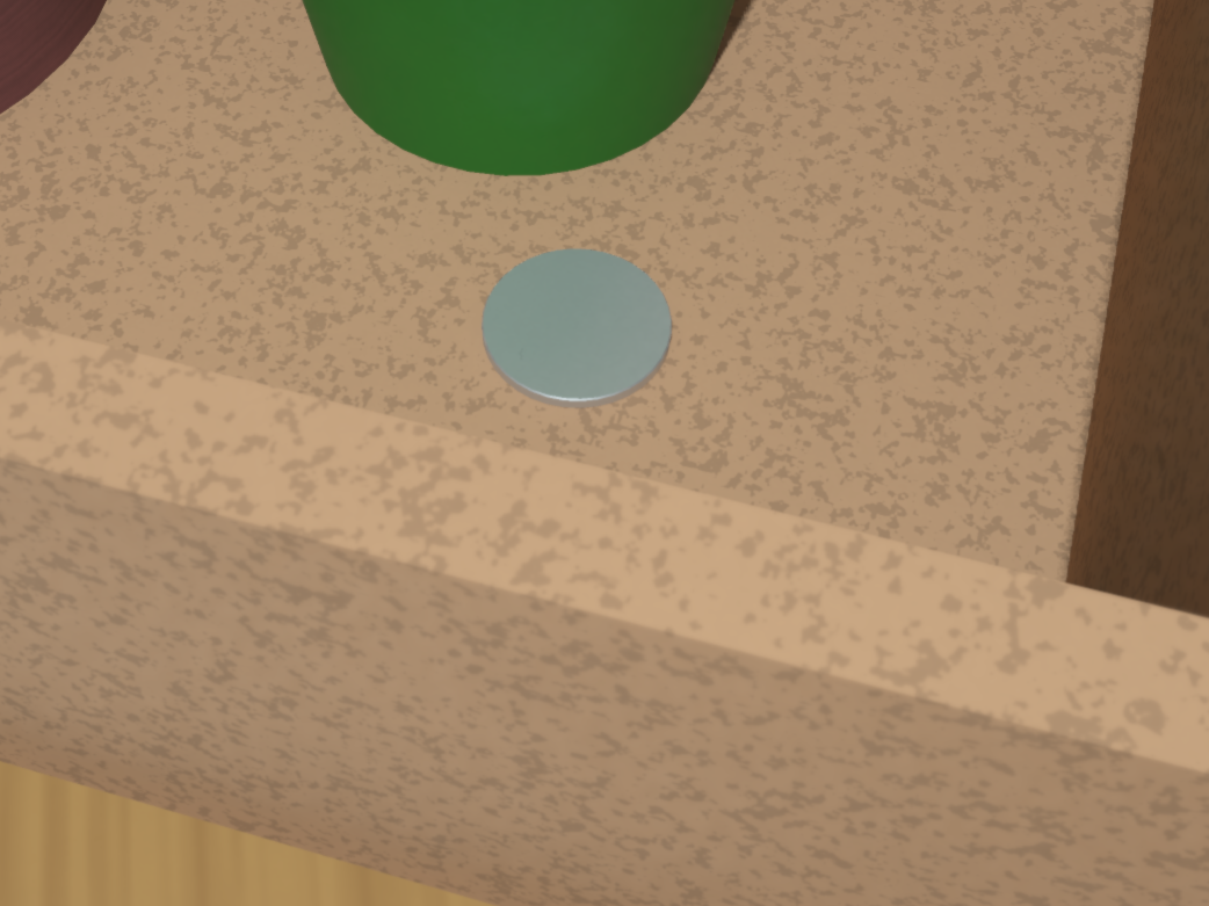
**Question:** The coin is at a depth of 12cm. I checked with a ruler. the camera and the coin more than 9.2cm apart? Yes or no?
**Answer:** yes

